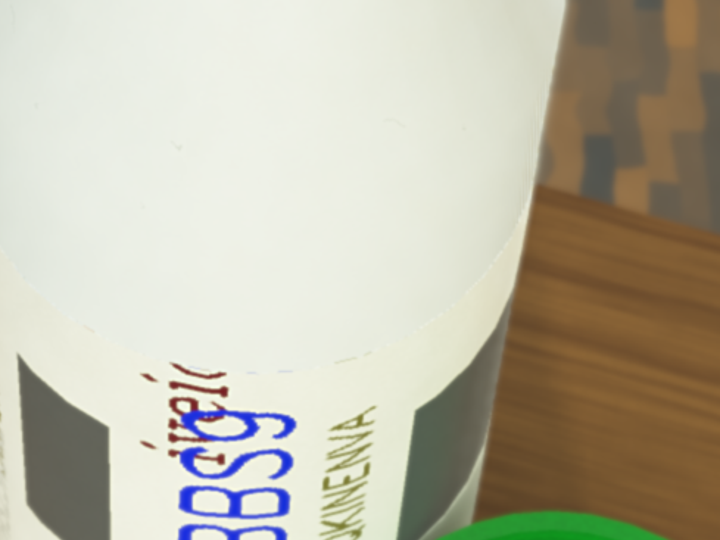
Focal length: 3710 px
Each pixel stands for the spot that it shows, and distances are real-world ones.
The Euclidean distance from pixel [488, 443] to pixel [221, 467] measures 14.6 centimeters.
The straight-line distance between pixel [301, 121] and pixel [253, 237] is 1.8 centimeters.
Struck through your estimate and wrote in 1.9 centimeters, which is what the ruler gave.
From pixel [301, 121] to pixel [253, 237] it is 1.9 centimeters.
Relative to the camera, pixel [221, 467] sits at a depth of 52.4 centimeters.
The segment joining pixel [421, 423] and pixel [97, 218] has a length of 7.9 centimeters.
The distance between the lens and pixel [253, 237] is 46.7 centimeters.
